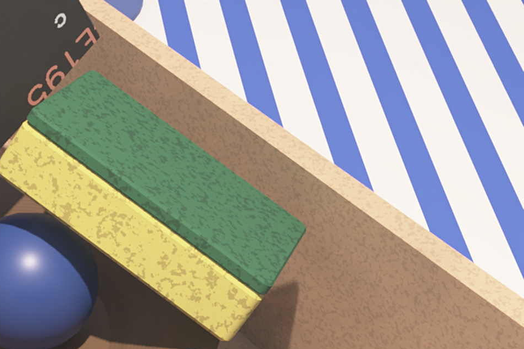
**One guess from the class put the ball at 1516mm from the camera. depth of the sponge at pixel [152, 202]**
~554mm

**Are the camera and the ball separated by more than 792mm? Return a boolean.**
false

